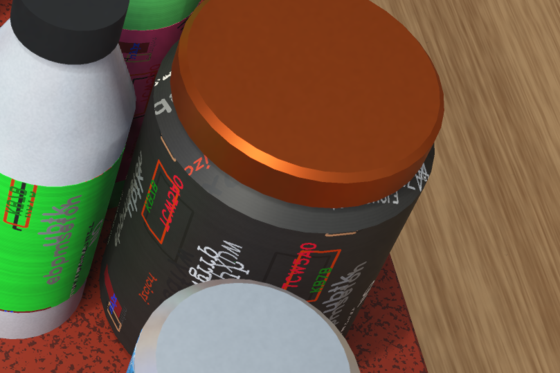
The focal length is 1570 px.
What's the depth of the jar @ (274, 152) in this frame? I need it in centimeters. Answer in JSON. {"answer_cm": 42}
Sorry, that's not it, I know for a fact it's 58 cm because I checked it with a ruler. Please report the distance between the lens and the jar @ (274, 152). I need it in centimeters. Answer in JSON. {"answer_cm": 58}
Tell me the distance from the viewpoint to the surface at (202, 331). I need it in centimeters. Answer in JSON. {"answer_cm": 49}
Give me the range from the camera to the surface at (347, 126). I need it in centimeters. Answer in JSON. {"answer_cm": 60}
